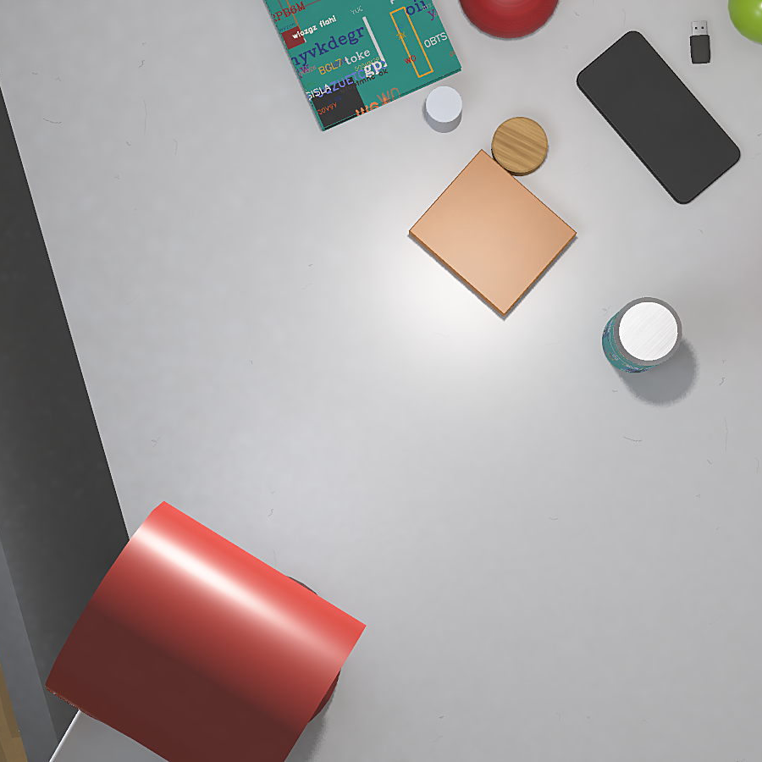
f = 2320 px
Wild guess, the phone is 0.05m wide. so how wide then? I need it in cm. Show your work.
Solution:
Distance from the camera ≈ 191.8 cm
Edge pixels: (626, 144), (689, 90)
Size in pixels = √((689 - 626)² + (144 - 90)²) = 83 px
Physical size = distance from the camera · size in pixels / focal length = 191.8 · 83 / 2320 = 6.9 cm
